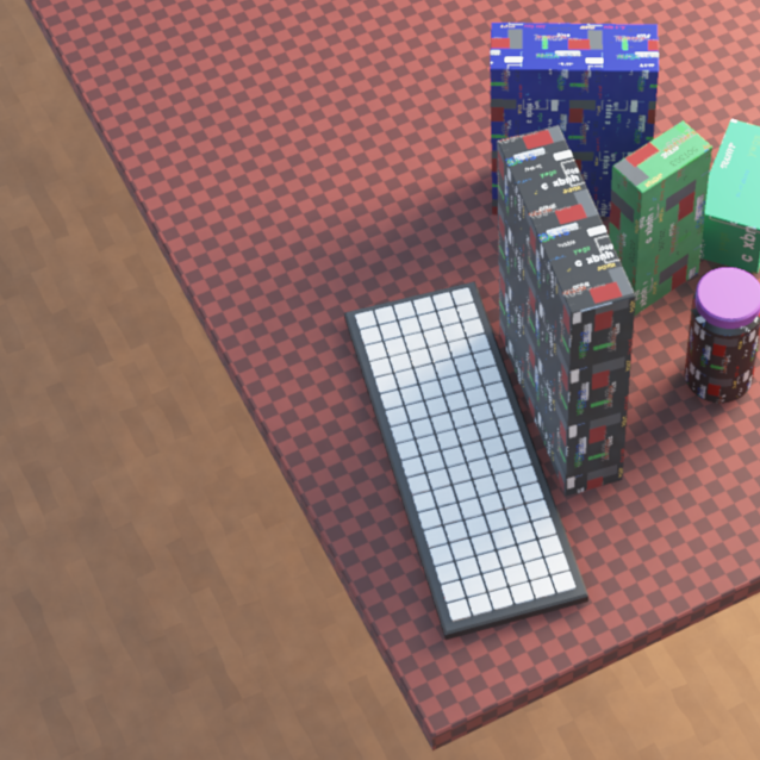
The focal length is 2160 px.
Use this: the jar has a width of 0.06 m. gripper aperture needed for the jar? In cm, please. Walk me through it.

True size = 6.0 cm (your figure)
Answer: 6.0 cm
